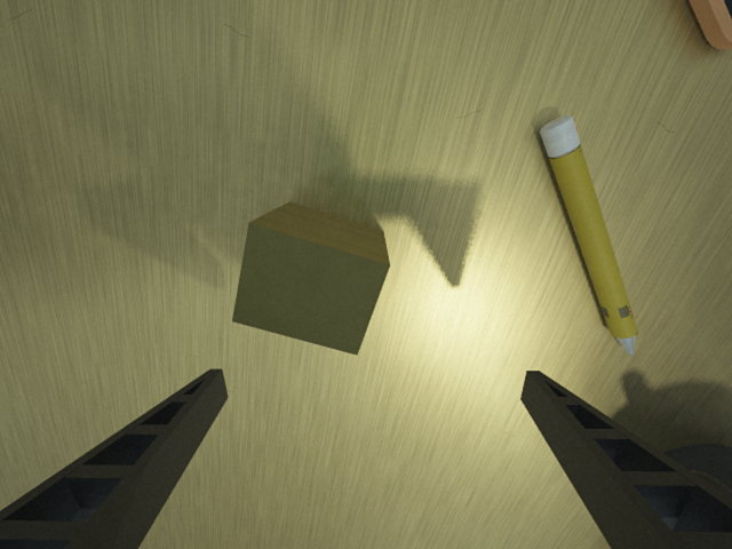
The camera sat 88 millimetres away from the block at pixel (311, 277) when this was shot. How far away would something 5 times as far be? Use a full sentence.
Going by the figure you gave, it's 440 millimetres.
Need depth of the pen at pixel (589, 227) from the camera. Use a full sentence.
Measured from the camera, the pen at pixel (589, 227) is 117 millimetres away.
